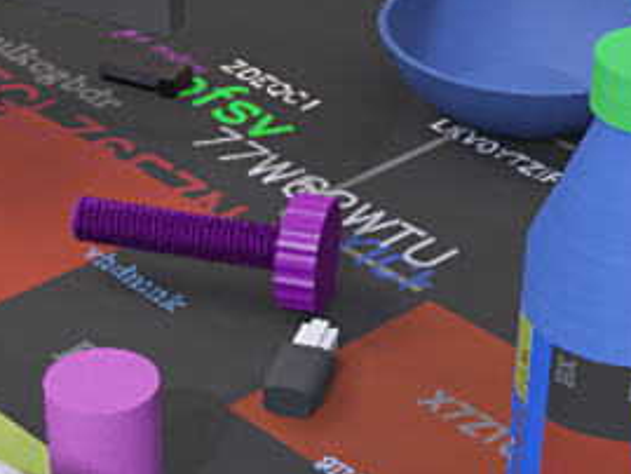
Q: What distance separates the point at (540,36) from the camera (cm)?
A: 83
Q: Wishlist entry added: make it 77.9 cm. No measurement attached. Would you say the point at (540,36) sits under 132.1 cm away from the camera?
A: Yes.
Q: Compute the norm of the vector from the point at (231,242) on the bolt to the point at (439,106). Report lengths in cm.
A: 13.2
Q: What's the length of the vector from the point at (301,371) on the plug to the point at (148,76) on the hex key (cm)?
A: 21.7
